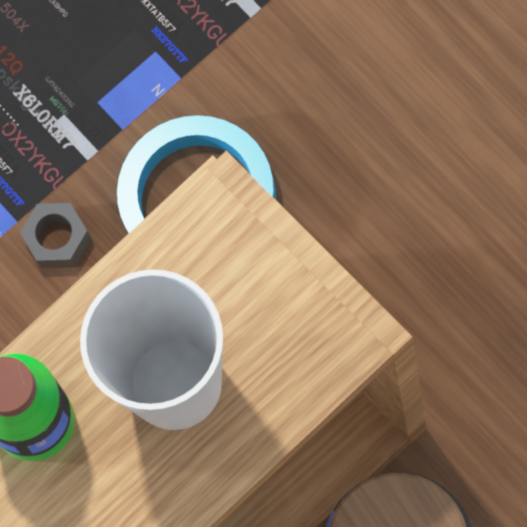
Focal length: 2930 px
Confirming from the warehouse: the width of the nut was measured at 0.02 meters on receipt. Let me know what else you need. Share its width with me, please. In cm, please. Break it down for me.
True size = 2.0 cm (from the question)
So the width is 2.0 cm.
